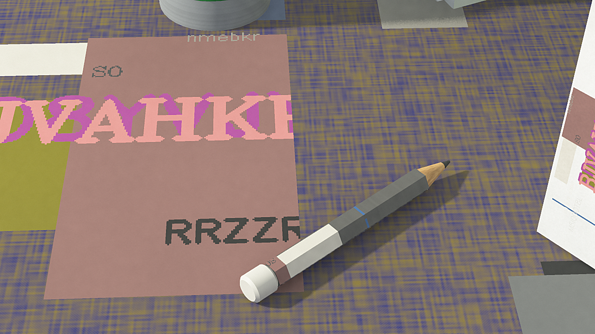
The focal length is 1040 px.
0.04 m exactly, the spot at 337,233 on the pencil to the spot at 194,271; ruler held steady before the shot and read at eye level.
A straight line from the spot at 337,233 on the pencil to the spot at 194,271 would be 0.04 m long.
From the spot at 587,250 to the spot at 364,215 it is 0.06 m.
